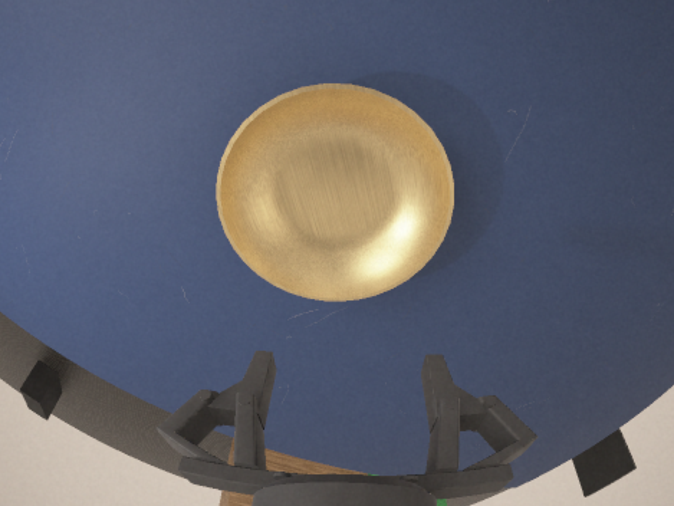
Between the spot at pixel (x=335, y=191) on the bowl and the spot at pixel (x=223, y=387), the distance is 11.6 in.
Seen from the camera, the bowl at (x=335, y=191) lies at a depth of 9.3 in.
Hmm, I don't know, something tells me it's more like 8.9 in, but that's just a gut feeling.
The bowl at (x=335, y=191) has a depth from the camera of 9.3 in.
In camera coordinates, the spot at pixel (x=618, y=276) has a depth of 10.9 in.
